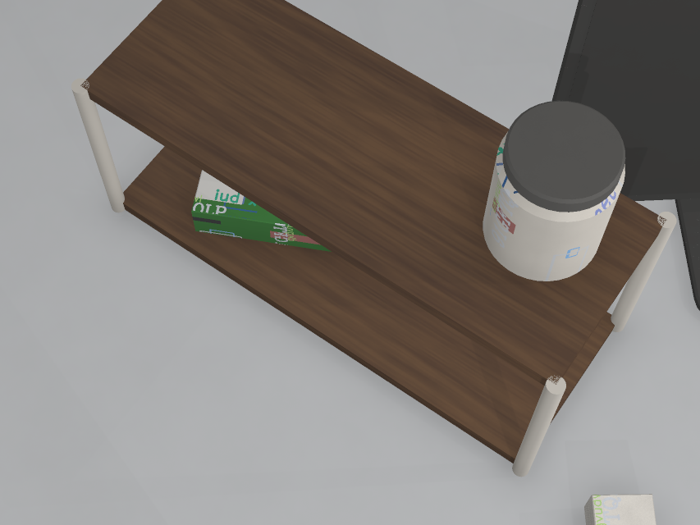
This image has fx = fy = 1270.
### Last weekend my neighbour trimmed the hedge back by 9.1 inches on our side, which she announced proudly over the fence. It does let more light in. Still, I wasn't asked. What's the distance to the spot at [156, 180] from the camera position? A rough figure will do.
approximately 45 inches

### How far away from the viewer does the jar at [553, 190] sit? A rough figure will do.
approximately 32 inches

